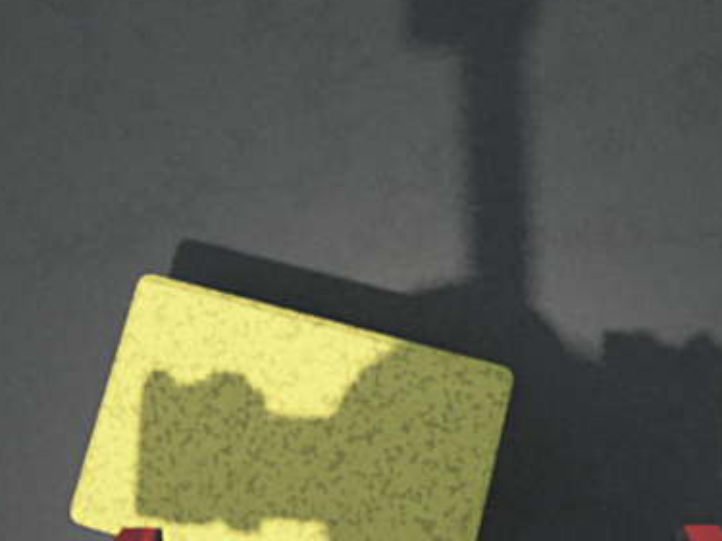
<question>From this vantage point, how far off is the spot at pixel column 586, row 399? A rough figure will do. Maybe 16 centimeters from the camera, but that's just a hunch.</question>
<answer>22 centimeters</answer>
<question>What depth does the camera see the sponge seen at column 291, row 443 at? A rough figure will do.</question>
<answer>19 centimeters</answer>
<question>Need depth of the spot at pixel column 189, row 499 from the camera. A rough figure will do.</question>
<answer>19 centimeters</answer>
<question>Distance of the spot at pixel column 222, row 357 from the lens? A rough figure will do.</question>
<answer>19 centimeters</answer>
